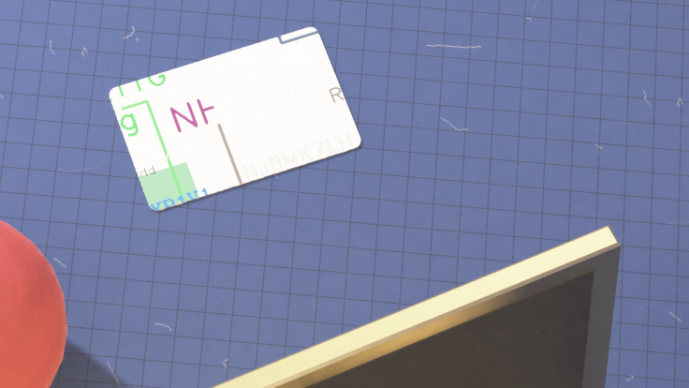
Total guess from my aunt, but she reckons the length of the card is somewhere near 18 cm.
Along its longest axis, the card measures 8.6 cm.
